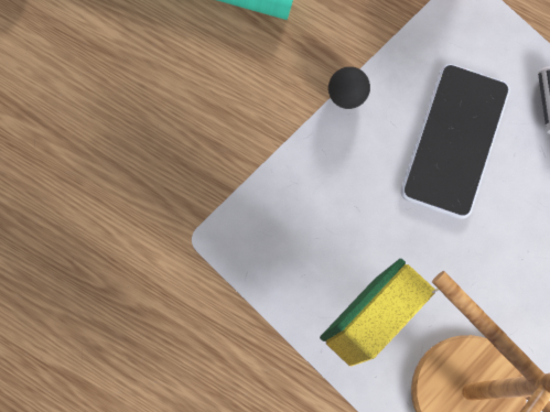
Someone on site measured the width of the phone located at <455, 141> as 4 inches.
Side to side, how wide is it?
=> 4 inches.
